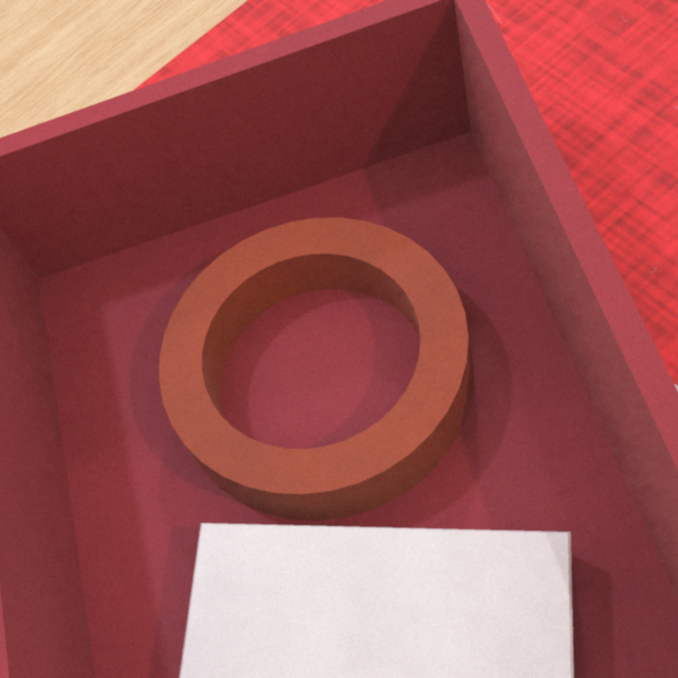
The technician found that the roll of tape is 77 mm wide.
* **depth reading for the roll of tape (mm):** 304
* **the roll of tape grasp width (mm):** 77
